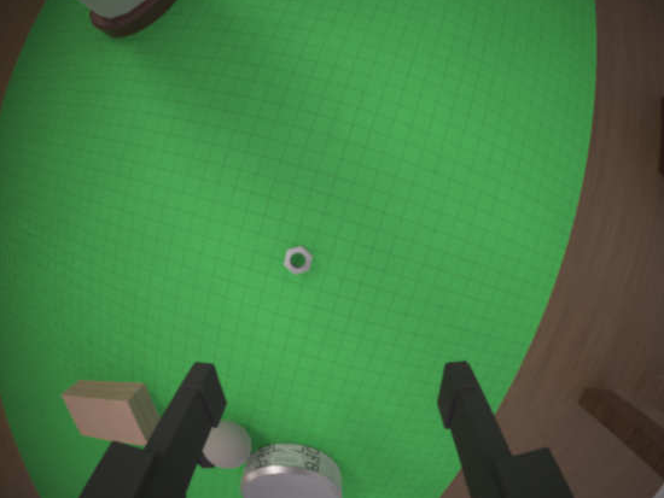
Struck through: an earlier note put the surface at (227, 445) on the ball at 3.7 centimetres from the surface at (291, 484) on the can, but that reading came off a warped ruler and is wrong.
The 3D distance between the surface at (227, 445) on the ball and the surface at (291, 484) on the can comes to 5.8 centimetres.
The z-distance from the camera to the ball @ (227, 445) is 18.4 centimetres.
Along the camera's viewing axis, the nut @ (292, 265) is 19.5 centimetres out.
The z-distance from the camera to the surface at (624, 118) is 82.3 centimetres.
